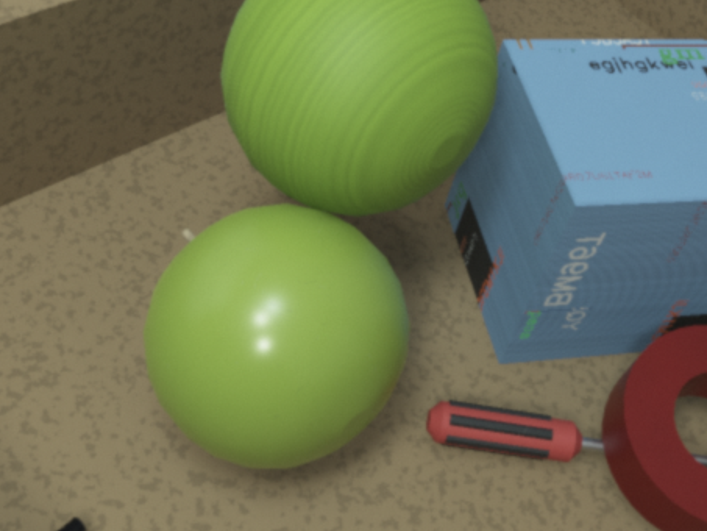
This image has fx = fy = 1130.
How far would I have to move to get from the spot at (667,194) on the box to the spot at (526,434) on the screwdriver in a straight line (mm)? That's roughly 79 mm.
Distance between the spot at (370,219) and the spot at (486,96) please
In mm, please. About 104 mm.
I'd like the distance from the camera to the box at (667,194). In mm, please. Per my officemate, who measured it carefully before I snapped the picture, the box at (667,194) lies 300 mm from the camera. 300 mm, going by the figure you gave.
